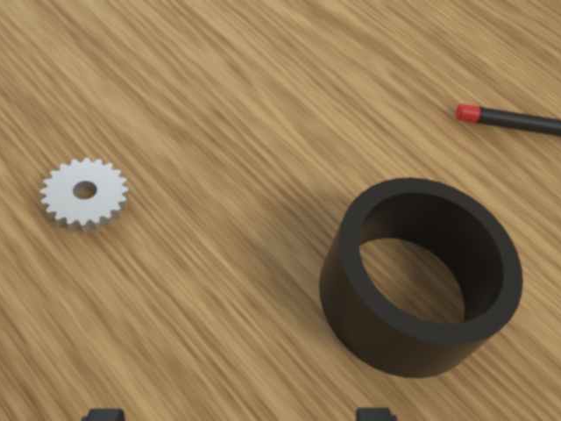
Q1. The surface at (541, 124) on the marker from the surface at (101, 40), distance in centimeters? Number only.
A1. 32.3

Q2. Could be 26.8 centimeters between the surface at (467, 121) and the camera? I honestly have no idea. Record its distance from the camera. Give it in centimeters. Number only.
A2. 40.7

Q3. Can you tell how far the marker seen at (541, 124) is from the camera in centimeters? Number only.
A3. 40.7

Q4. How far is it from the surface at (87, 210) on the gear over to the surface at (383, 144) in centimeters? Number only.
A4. 19.7

